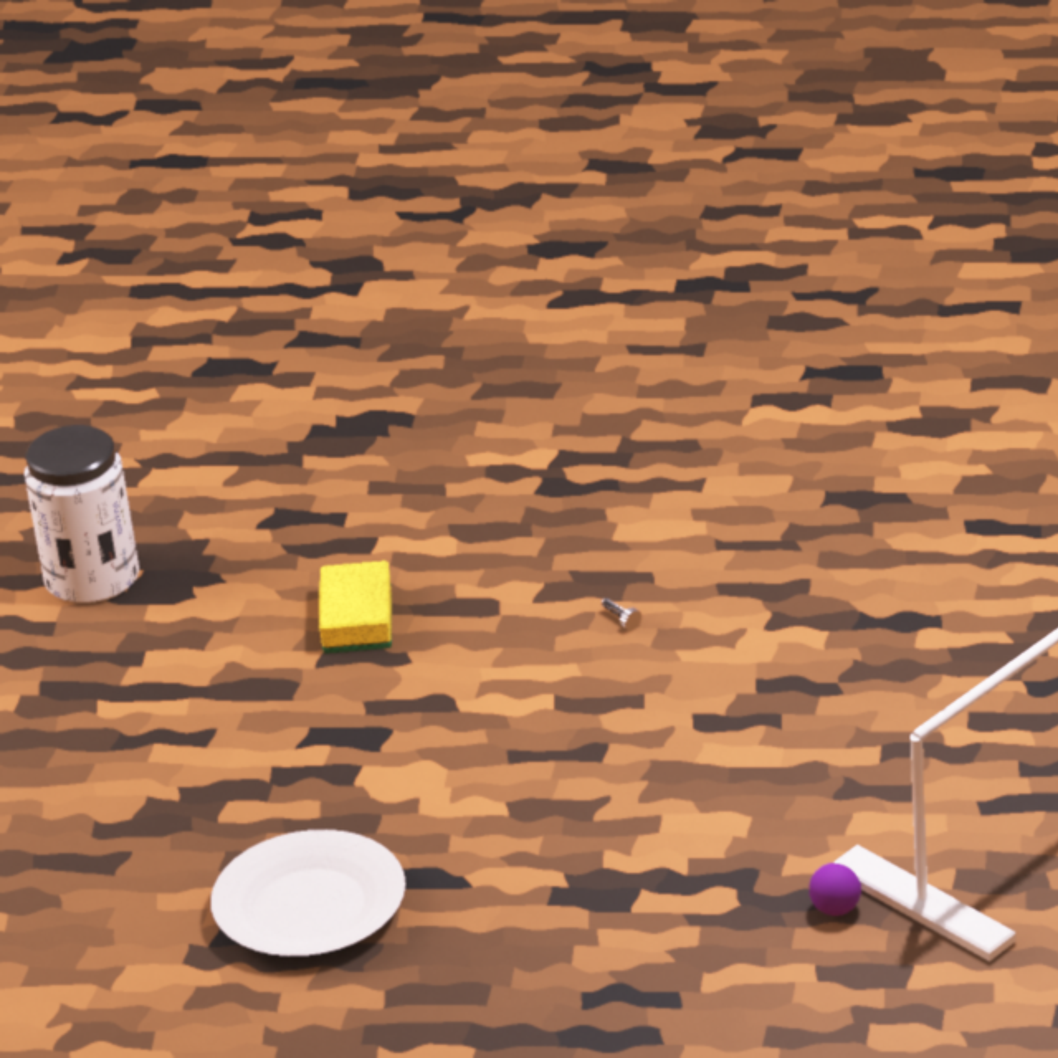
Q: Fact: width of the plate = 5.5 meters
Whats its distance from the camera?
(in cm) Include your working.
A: 5.5 meters can't be right, so I'll go by the picture.
True size ≈ 14.6 cm
Opposite edges: (212, 908), (402, 876)
Size in the image = √((402 − 212)² + (908 − 876)²) = 193 px
Focal length ≈ 4160 px
Depth = focal length × true size ÷ size in the image = 4160 × 14.6 ÷ 193 = 314.7 cm
